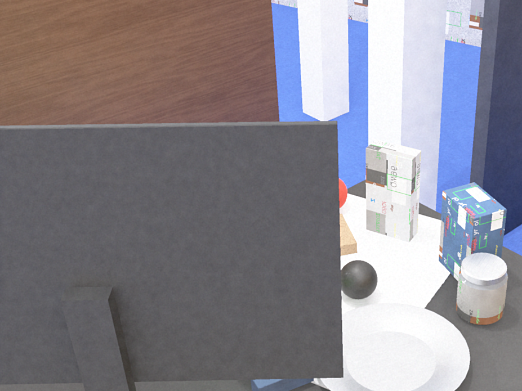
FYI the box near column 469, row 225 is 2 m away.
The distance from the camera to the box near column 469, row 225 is 2 m.
